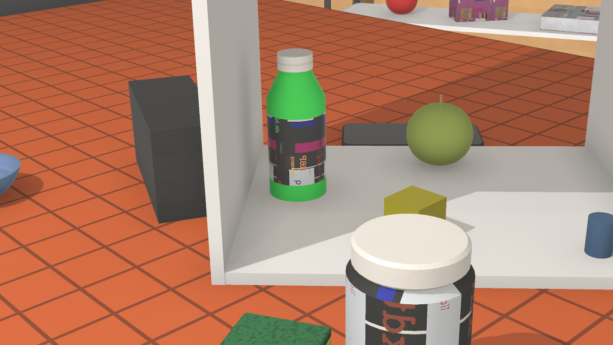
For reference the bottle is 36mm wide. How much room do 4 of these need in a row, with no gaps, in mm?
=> It works out to 144mm.
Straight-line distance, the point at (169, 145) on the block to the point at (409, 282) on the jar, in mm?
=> I get 237mm.
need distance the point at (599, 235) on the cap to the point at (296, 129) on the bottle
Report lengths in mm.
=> 185mm
